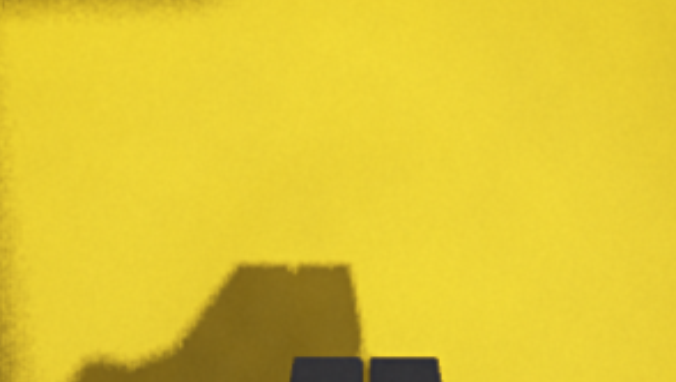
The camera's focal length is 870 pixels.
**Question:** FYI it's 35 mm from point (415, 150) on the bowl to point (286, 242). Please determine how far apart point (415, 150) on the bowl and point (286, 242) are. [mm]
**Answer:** 35 mm

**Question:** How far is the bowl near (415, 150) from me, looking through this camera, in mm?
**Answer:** 191 mm

